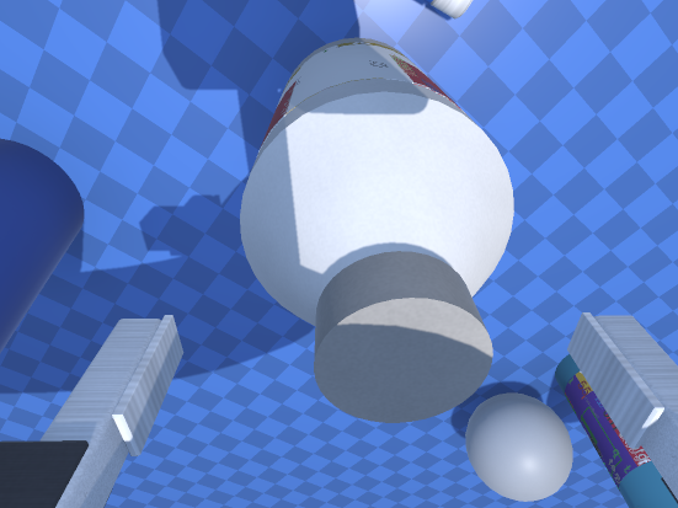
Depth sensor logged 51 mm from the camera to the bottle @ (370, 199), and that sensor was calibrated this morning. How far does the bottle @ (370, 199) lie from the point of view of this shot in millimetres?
51 mm
